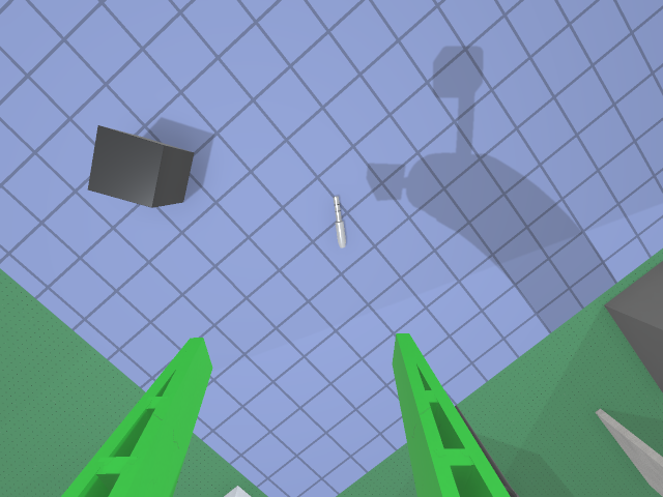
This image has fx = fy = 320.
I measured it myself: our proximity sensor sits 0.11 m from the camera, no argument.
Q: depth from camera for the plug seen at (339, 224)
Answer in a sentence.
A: That's 0.375 m.
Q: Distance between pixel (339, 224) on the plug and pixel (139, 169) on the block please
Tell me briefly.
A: Straight line: 0.205 m.
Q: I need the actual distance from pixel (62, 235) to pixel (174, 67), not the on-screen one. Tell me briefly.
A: About 0.226 m.
